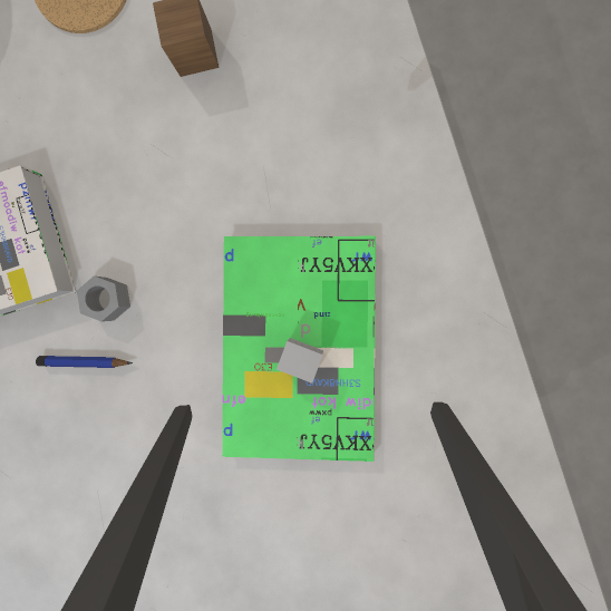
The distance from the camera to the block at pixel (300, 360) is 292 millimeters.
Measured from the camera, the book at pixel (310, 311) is 320 millimeters away.
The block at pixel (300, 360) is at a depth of 292 millimeters.
